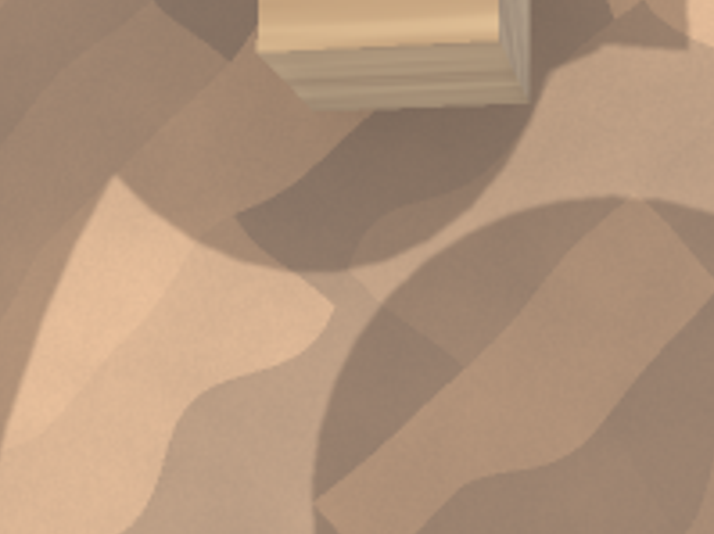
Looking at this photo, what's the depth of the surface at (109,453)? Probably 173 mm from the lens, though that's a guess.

285 mm.

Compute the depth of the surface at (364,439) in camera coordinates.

277 mm.

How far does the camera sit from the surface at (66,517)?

285 mm.

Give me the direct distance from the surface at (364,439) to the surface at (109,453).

41 mm.

